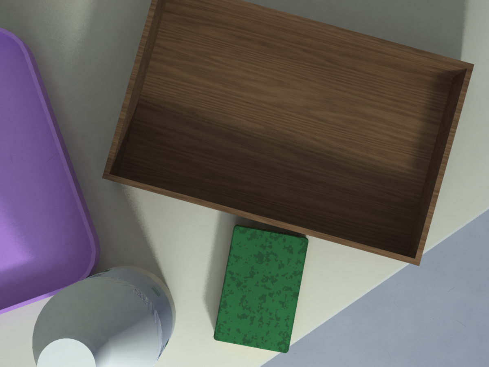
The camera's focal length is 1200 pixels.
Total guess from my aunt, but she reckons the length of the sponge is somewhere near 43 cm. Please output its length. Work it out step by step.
Depth ≈ 88.2 cm
Edges: (250, 346), (271, 230)
Apparent size = sqrt((271 - 250)^2 + (346 - 230)^2) = 118 px
Physical size = depth * apparent size / focal length = 88.2 * 118 / 1200 = 8.7 cm
